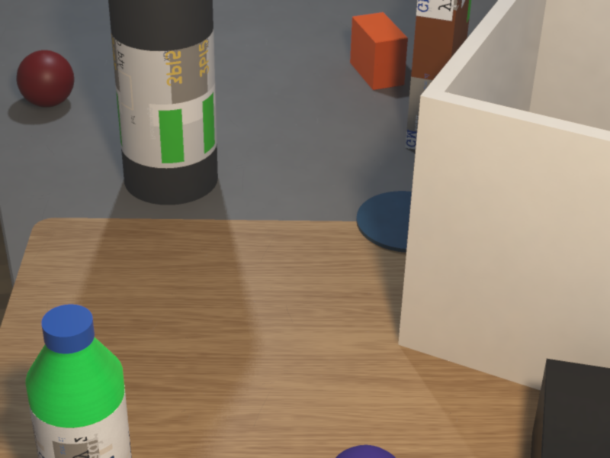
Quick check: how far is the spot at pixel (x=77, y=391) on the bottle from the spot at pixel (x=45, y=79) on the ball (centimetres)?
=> approx. 53.6 cm
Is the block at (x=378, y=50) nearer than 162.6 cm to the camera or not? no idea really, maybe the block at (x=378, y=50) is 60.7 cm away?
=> yep
